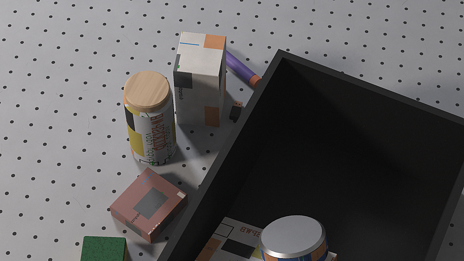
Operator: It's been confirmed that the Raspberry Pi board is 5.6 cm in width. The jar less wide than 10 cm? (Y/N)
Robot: Y.
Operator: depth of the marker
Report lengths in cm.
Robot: About 144 cm.
